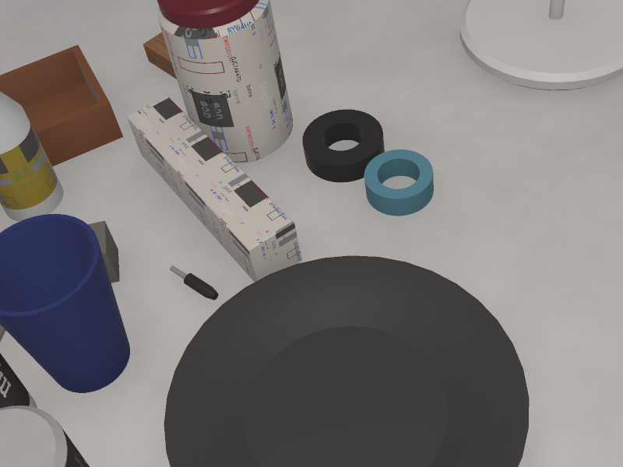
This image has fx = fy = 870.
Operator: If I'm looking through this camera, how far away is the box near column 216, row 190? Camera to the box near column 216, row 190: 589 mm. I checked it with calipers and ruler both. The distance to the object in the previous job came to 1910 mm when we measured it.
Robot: 589 mm
